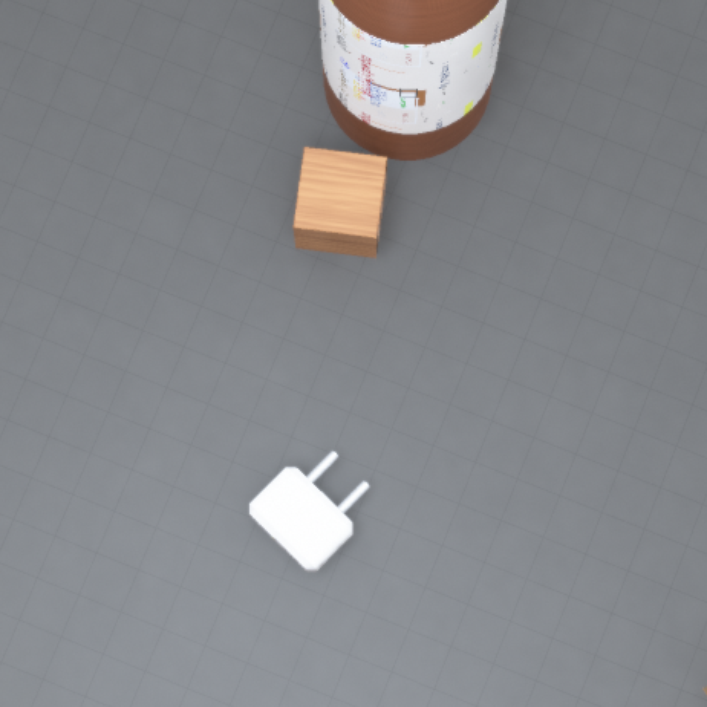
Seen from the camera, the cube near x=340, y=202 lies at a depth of 951 millimeters.
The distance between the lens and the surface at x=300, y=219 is 950 millimeters.
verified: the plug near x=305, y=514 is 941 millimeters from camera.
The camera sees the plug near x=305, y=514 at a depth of 941 millimeters.
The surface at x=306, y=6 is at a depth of 1008 millimeters.
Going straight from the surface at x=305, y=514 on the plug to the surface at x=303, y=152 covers 157 millimeters.
